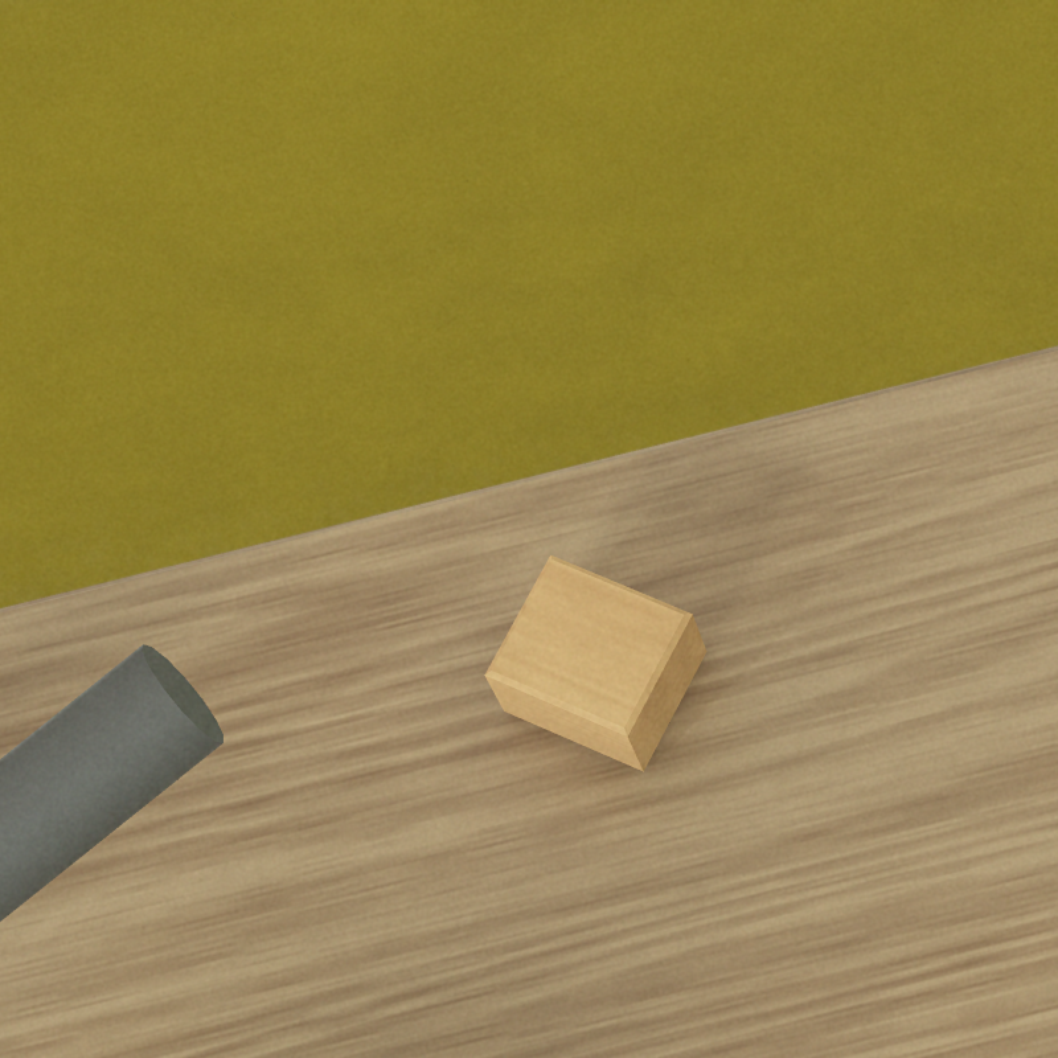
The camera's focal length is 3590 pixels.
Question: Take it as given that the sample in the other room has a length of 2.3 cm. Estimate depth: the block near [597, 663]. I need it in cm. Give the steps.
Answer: Actual span ≈ 3.4 cm
Edges: (512, 625), (681, 698)
Span in pixels = √((681 - 512)² + (698 - 625)²) = 184 px
Depth = focal length × actual span / span in pixels = 3590 × 3.4 / 184 = 66.3 cm
